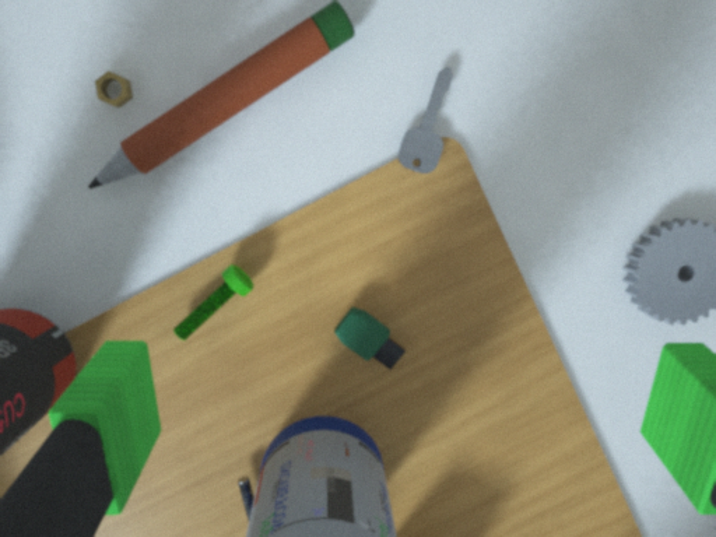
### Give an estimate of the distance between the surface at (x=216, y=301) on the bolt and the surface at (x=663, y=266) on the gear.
21.2 cm

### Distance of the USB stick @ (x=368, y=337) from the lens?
25.6 cm

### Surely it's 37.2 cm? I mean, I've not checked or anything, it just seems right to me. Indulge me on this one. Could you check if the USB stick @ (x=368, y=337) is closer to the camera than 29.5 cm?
yes

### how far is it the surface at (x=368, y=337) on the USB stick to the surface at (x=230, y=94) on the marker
12.4 cm

